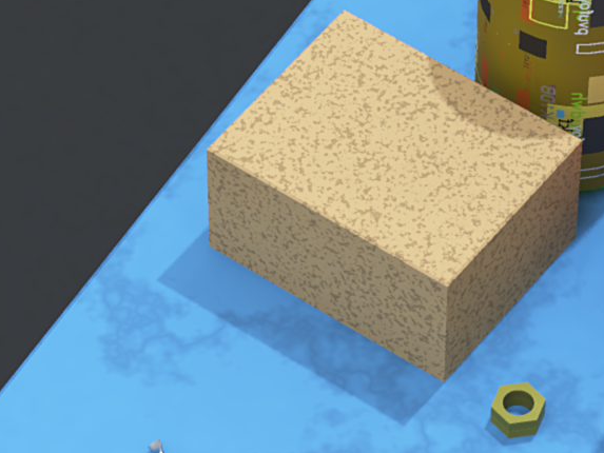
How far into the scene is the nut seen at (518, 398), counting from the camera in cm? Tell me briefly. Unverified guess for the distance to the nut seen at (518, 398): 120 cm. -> 158 cm.
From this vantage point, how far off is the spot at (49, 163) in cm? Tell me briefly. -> 265 cm or so.
